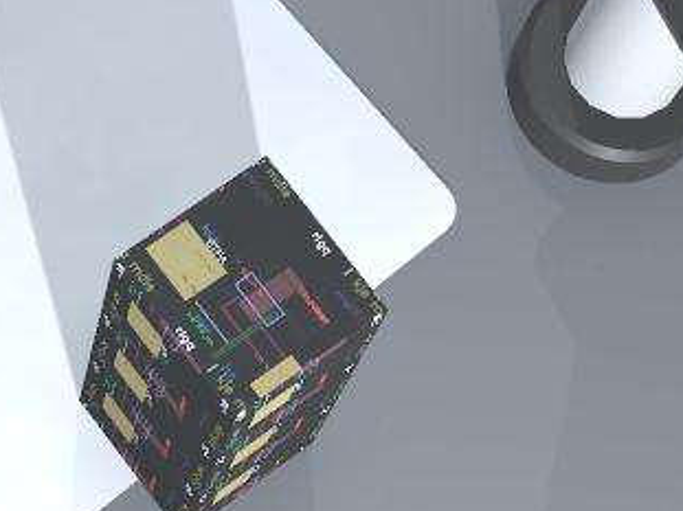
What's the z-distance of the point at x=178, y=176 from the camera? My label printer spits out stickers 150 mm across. 1210 mm
